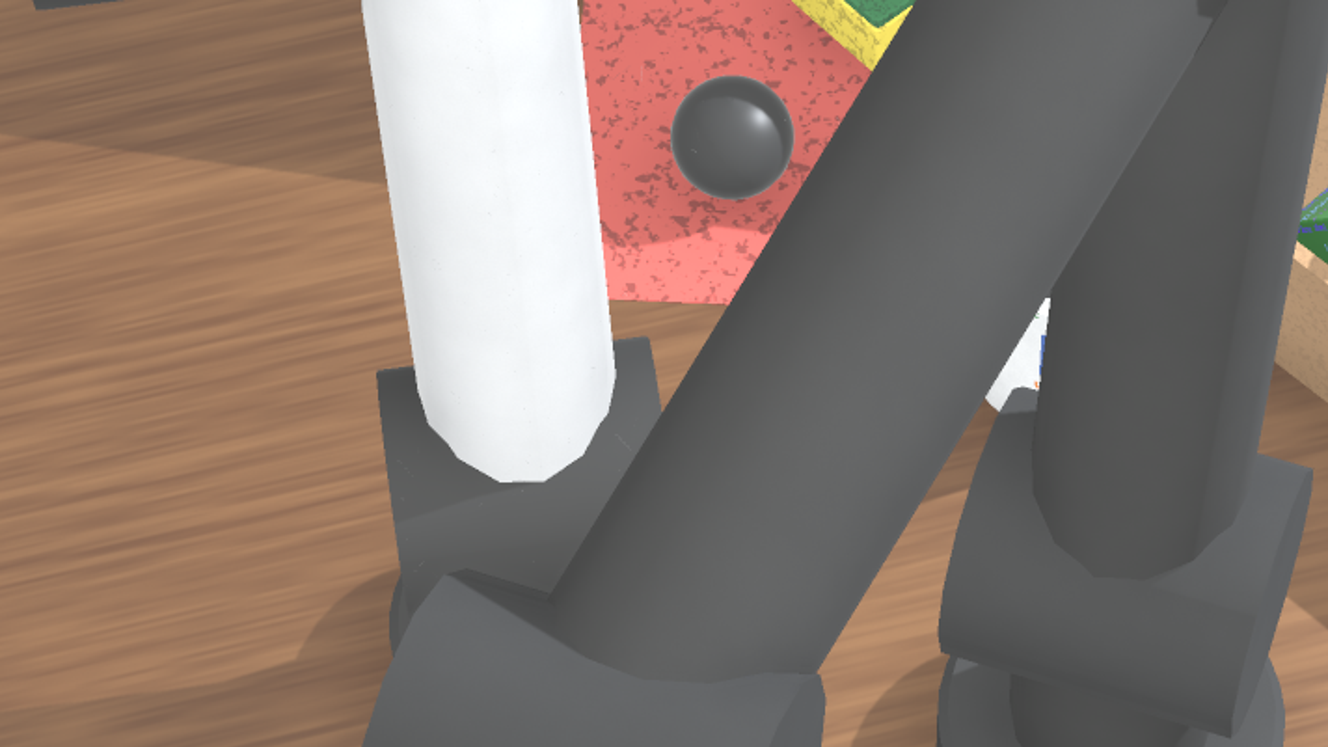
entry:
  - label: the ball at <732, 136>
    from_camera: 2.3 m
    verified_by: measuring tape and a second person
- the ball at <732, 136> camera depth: 2.3 m
